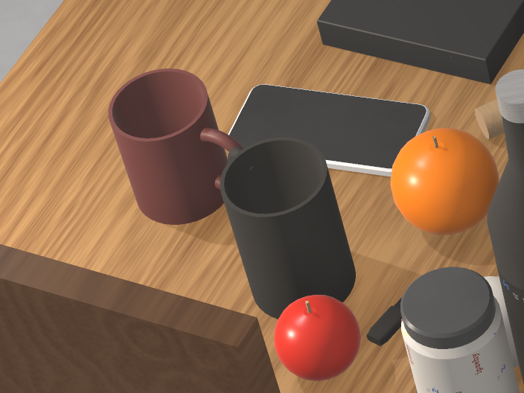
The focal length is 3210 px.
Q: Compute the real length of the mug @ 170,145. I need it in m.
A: about 0.11 m
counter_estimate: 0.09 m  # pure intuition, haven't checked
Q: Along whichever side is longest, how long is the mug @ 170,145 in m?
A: about 0.11 m
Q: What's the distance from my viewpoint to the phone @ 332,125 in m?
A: about 2.4 m
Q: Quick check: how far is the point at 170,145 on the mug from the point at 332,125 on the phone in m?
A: about 0.15 m
